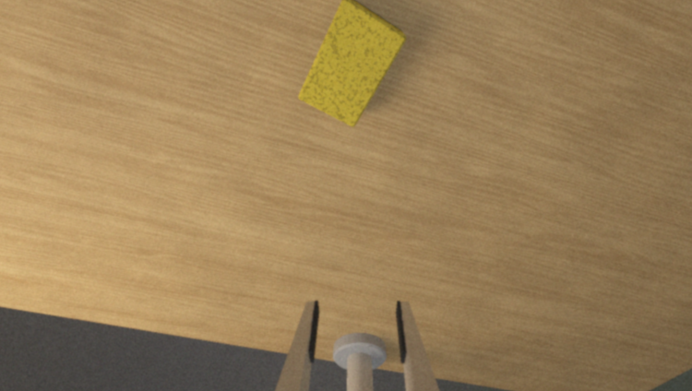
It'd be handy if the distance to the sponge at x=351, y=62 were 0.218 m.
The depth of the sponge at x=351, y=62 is 0.251 m.
